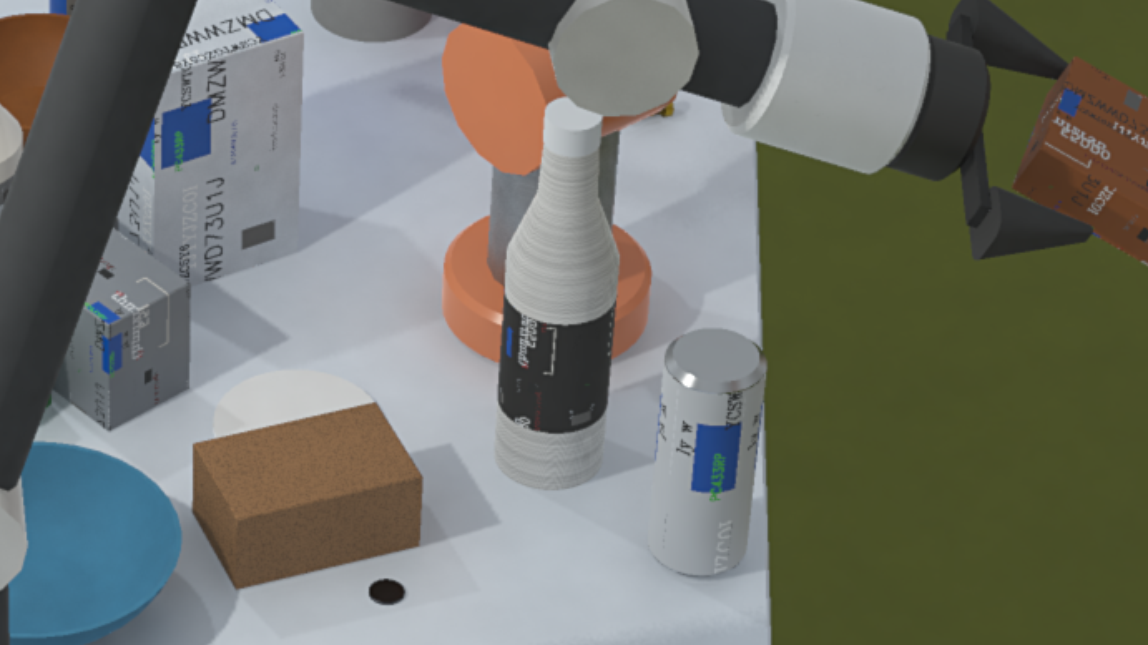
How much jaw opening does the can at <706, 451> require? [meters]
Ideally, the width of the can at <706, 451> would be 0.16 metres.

0.05

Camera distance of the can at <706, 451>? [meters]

2.53

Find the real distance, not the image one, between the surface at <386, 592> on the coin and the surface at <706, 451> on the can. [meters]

0.19

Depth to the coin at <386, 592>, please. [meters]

2.57

